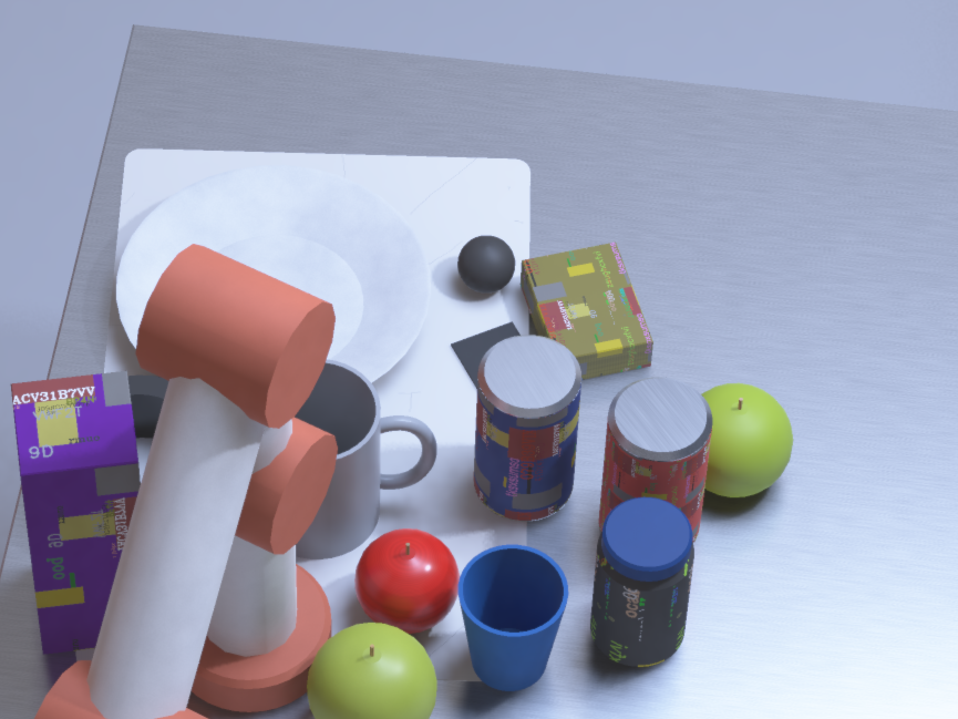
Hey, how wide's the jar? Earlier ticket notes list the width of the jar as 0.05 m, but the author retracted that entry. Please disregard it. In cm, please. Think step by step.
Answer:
Distance from the camera ~ 226.1 cm
Opposite edges: (595, 577), (690, 586)
Apparent span = sqrt((690 - 595)**2 + (586 - 577)**2) = 95 px
Focal length ~ 3650 px
Actual span = distance from the camera * apparent span / focal length = 226.1 * 95 / 3650 = 5.9 cm
